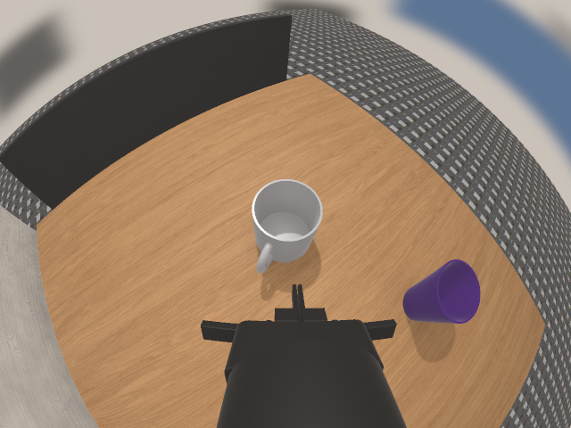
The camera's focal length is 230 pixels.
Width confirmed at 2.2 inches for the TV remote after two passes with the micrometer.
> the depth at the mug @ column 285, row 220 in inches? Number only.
15.3
